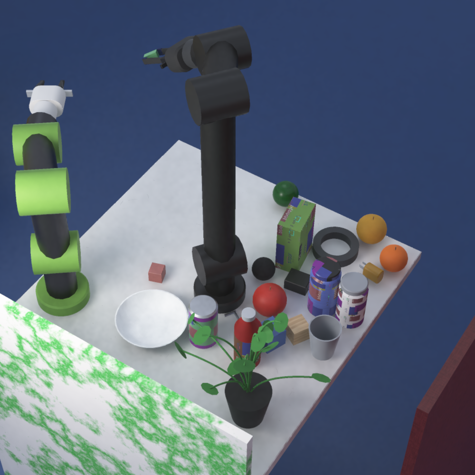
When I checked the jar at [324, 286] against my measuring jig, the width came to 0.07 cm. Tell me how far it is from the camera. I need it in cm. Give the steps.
0.07 cm can't be right, so I'll go by the picture.
Real size: about 6.5 cm
Edge pixels: (309, 285), (338, 288)
Size in pixels = sqrt((338 - 309)^2 + (288 - 285)^2) = 29 px
Focal length: about 1070 px
Distance = focal length * real size / size in pixels = 1070 * 6.5 / 29 = 239.8 cm
